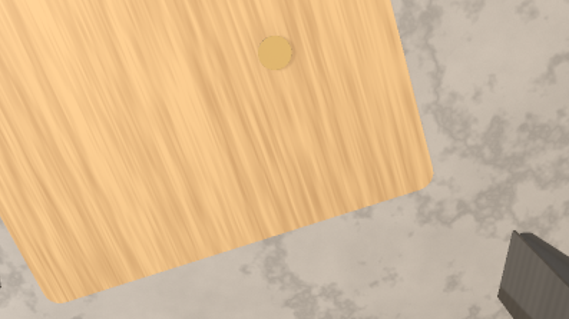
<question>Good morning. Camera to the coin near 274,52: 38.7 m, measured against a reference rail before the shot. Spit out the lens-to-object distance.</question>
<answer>38.7 m can't be right. It looks like about 38.7 cm.</answer>
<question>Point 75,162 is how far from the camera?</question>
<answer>40.5 cm</answer>
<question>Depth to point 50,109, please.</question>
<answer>39.2 cm</answer>
